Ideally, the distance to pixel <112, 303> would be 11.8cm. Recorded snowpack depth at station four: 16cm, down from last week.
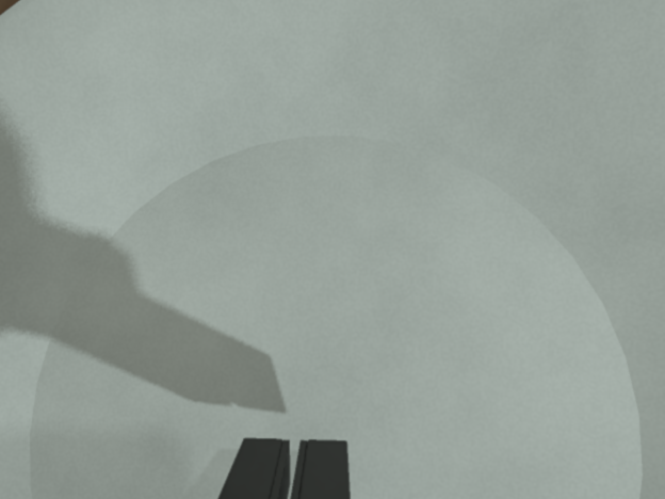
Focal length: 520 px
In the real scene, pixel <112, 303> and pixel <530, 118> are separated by 10.6cm, point to point.
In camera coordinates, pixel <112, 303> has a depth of 12.7cm.
